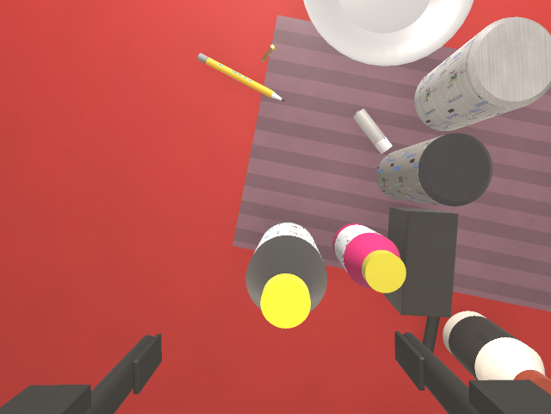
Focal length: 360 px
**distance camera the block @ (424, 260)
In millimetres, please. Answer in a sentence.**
The range from the camera to the block @ (424, 260) is 332 millimetres.

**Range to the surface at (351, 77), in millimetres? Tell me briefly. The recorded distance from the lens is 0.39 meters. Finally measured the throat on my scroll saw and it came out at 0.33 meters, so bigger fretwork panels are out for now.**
The surface at (351, 77) is at a depth of 390 millimetres.

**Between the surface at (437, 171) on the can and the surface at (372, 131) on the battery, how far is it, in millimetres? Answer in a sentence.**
The straight-line distance between the surface at (372, 131) on the battery and the surface at (437, 171) on the can is 132 millimetres.

